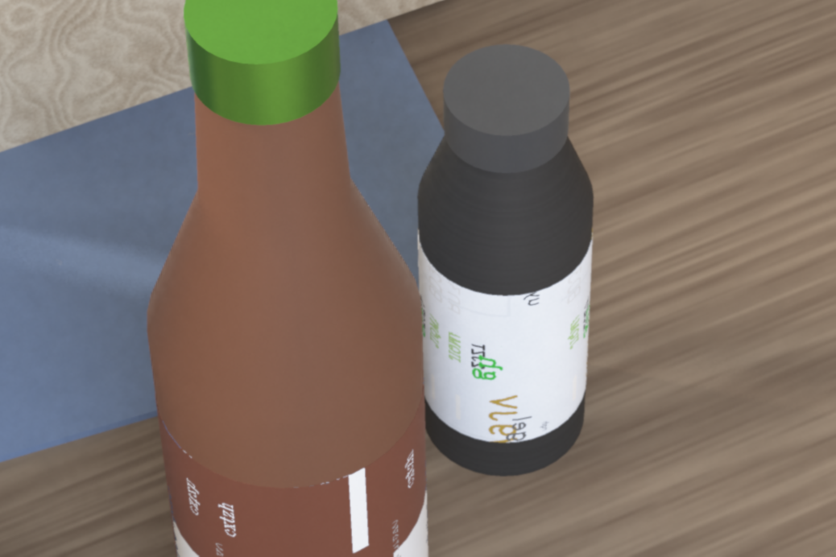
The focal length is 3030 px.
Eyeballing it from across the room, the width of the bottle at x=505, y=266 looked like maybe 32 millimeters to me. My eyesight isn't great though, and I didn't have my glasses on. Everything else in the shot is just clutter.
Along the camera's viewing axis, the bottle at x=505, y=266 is 733 millimeters out.
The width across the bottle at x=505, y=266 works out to 42 millimeters.
